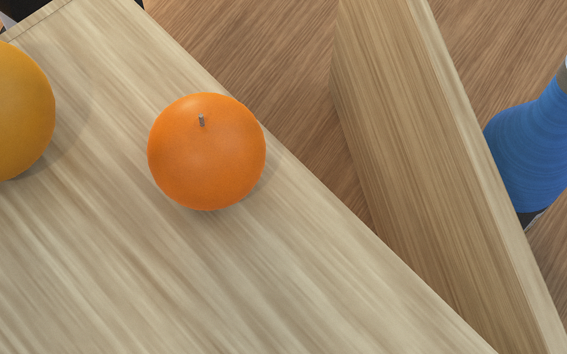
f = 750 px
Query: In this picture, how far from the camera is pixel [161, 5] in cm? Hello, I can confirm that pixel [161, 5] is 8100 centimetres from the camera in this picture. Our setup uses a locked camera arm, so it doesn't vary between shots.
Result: 8100 centimetres can't be right. It looks like about 85.2 centimetres.
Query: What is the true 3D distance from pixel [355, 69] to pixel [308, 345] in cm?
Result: Around 33.7 centimetres, point to point.
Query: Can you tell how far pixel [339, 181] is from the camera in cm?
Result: 76.3 centimetres from the camera.
